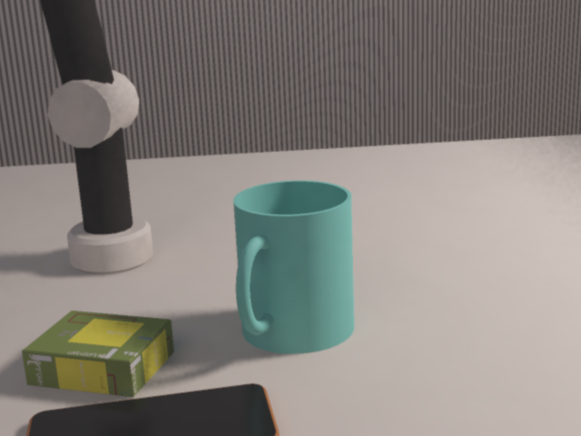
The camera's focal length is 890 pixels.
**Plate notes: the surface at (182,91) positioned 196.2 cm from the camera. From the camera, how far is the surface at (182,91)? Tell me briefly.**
It's 196.2 cm, as stated.

